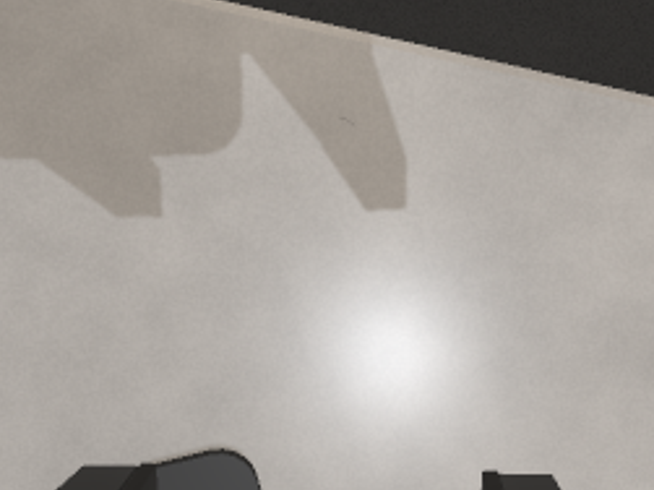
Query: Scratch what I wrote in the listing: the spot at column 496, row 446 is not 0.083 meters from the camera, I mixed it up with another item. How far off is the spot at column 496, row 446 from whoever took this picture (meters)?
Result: 0.199 meters
